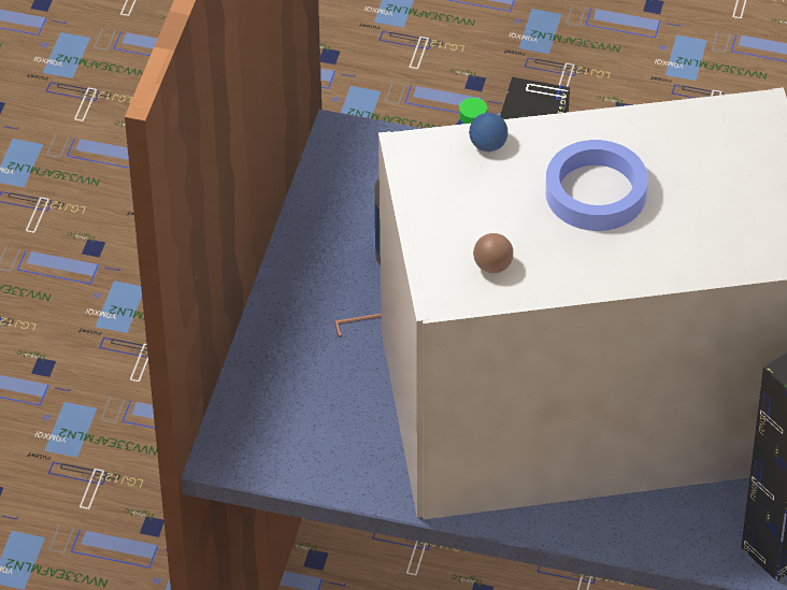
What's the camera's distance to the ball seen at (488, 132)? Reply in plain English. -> Depth: 3.41 m.
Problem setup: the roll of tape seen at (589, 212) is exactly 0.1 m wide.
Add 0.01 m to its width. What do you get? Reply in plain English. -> That comes to 0.11 m.
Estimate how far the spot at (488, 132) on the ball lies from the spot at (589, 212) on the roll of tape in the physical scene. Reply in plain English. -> 0.14 m
